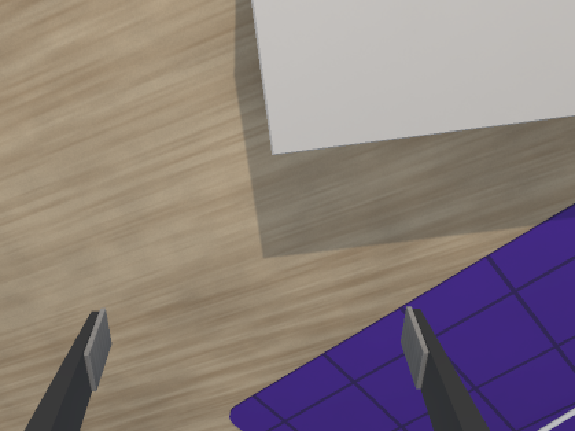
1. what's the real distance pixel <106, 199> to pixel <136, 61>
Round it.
8 cm.
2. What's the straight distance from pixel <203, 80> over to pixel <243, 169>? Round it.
5 cm.
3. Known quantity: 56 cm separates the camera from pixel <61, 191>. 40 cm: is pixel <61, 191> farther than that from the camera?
Yes.
